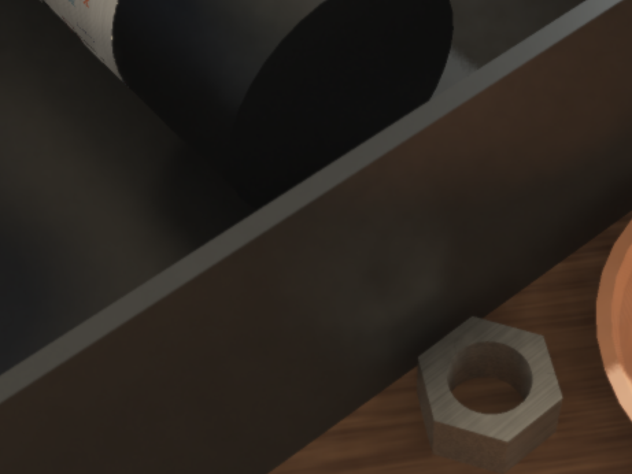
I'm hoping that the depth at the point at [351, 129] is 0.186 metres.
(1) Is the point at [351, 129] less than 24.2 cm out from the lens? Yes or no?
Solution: No.
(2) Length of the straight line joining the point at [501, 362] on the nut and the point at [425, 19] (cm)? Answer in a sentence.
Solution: Measured in 3D, the distance from the point at [501, 362] on the nut to the point at [425, 19] is 7.3 cm.
